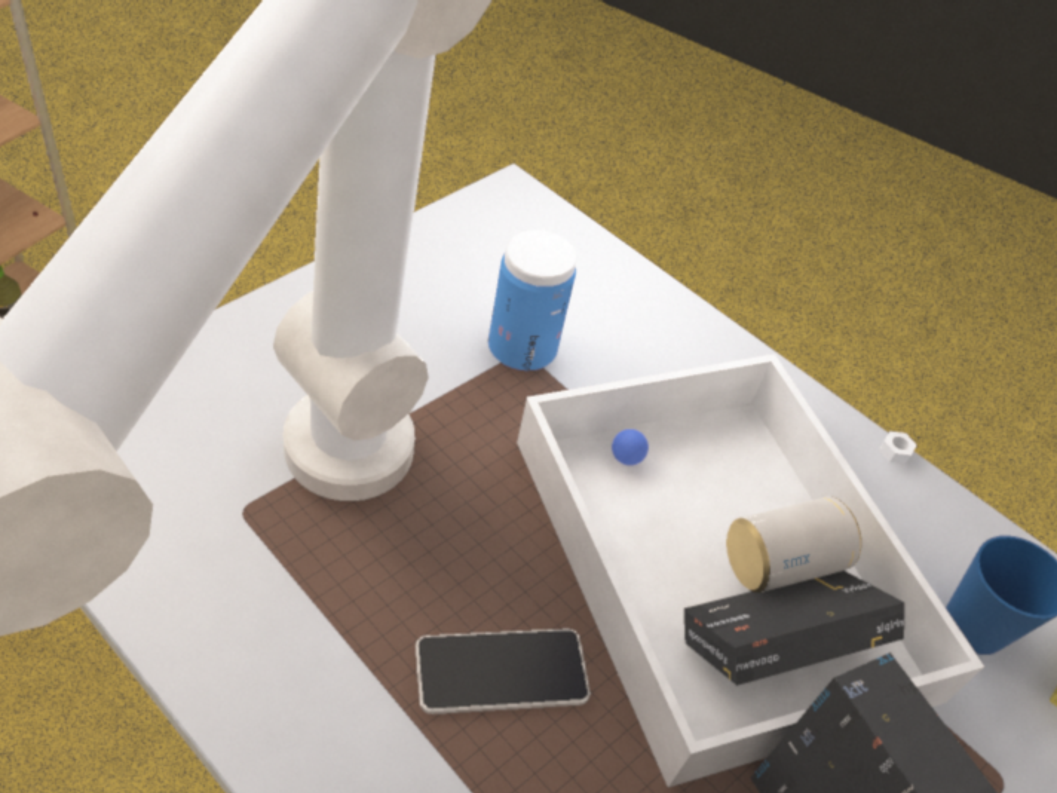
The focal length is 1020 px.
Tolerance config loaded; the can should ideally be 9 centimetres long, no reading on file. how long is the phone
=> 15.6 centimetres
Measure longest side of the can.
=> 12.5 centimetres
